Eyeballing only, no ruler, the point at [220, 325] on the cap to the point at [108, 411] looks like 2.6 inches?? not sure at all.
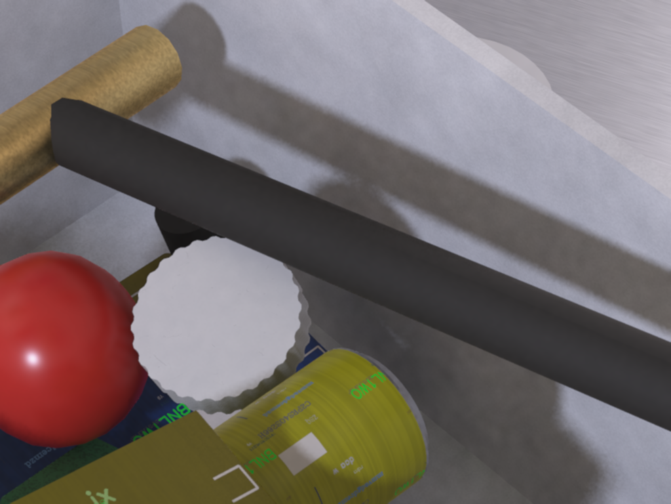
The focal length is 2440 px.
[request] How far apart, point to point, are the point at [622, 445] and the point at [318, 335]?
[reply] 7.1 inches
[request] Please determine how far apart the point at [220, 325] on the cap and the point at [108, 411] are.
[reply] 2 inches
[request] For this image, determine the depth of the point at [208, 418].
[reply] 35.8 inches
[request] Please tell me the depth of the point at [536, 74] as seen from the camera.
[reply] 44.1 inches
